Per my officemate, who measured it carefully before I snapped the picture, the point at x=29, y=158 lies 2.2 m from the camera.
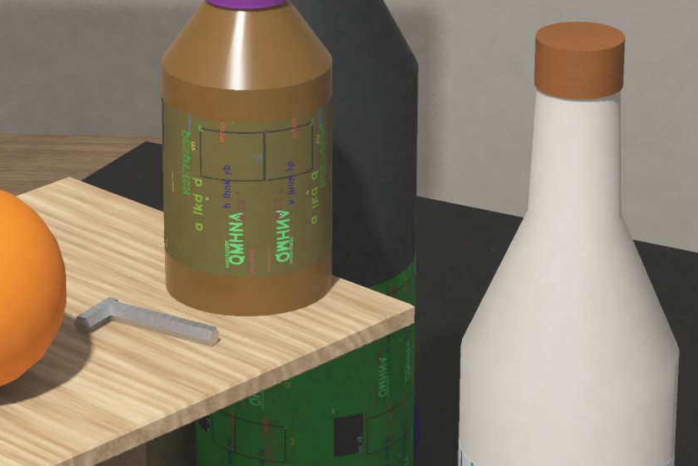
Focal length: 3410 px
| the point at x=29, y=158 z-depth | 2.2 m |
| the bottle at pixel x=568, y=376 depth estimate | 0.841 m |
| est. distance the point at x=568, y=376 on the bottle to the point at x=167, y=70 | 0.126 m |
